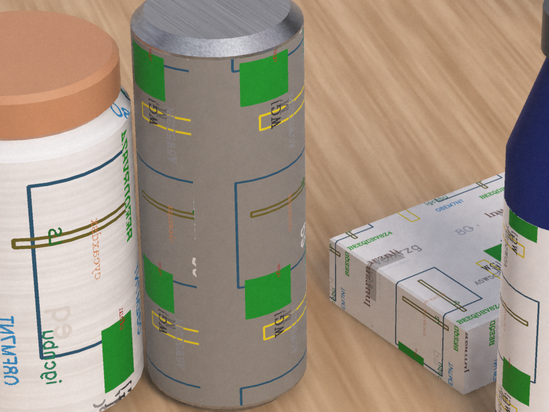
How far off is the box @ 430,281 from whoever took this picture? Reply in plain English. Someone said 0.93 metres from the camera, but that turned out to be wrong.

Around 0.771 metres.

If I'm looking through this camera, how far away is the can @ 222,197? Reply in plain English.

The can @ 222,197 sits about 0.708 metres away.

